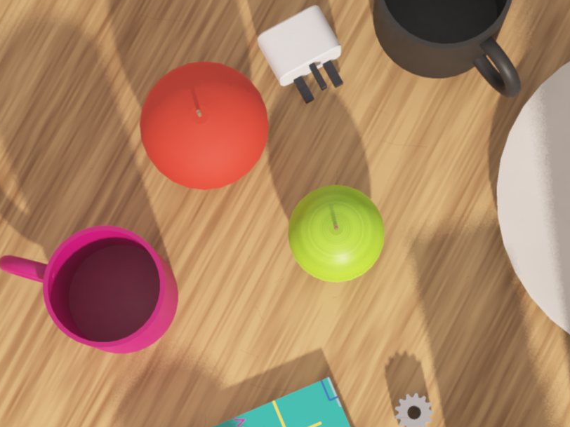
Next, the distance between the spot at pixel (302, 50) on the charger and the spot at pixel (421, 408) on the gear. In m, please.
Roughly 0.243 metres
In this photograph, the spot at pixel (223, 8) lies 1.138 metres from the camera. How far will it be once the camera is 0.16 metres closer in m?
0.978 metres
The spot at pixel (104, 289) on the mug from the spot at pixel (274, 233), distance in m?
Roughly 0.117 metres
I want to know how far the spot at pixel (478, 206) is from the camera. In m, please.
Roughly 1.116 metres
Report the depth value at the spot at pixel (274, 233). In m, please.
Roughly 1.118 metres
